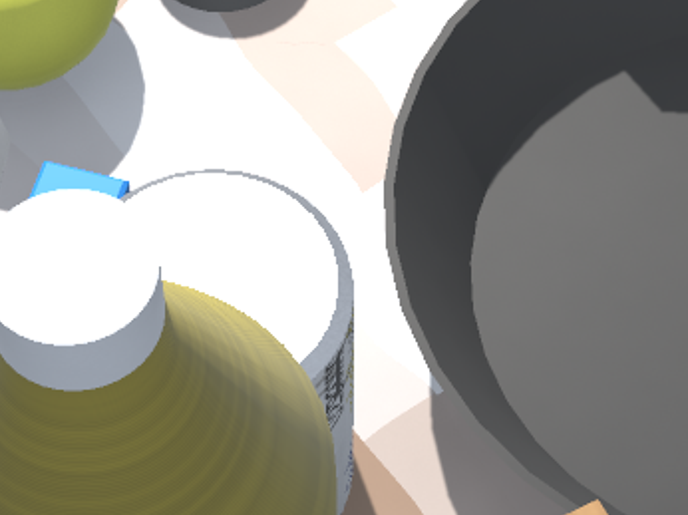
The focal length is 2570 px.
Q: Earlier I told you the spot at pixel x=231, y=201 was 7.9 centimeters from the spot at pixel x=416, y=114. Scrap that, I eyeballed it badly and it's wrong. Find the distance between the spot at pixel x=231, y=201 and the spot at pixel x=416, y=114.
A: 11.2 centimeters.
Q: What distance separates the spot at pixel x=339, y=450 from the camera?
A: 70 centimeters.
